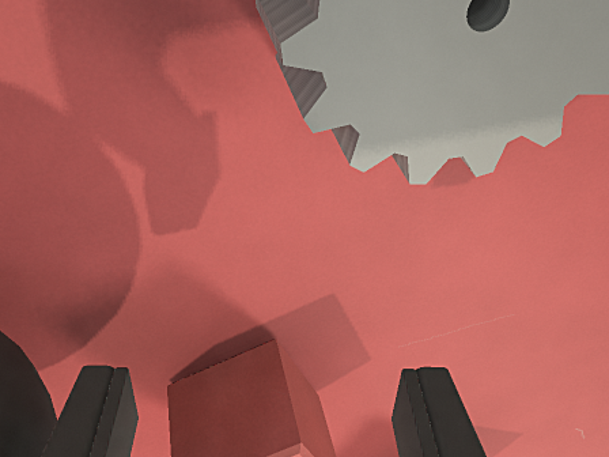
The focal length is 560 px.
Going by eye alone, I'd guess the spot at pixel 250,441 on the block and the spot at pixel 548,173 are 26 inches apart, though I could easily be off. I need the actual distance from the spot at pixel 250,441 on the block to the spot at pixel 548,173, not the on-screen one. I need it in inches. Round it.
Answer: 3
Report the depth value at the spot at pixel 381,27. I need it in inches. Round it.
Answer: 3
